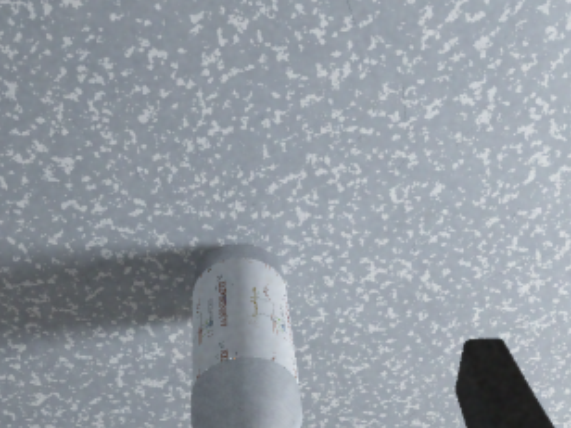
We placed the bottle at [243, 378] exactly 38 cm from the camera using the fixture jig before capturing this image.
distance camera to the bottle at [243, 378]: 38 cm
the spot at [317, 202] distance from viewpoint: 46.8 cm
